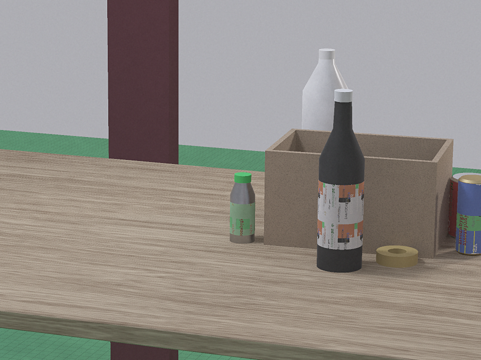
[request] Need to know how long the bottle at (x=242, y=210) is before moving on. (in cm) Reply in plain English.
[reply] Along its longest axis, the bottle at (x=242, y=210) measures 13 centimeters.
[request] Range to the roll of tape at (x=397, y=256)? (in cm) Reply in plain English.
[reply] The scene depth at the roll of tape at (x=397, y=256) is 271 centimeters.
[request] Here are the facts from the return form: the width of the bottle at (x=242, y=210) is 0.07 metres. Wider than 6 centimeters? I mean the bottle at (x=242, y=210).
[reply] yes
